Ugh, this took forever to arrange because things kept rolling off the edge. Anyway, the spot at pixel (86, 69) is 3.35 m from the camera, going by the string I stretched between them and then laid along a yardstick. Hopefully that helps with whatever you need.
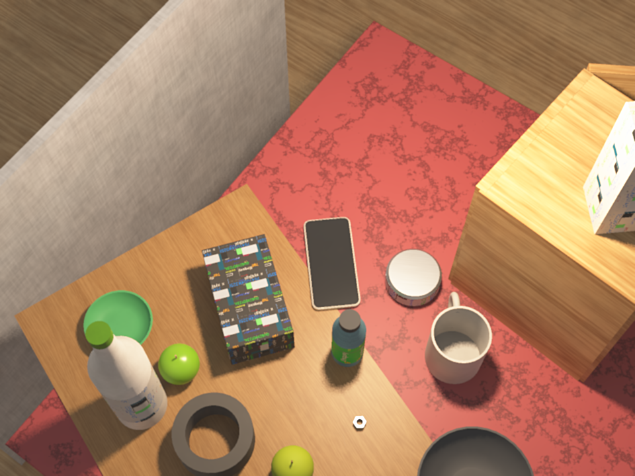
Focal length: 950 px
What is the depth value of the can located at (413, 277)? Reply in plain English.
The depth is 1.97 m.
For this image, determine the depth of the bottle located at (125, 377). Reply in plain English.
Depth: 1.63 m.
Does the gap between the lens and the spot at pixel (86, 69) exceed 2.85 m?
Yep
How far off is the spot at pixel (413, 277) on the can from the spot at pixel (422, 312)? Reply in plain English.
I get 0.08 m.
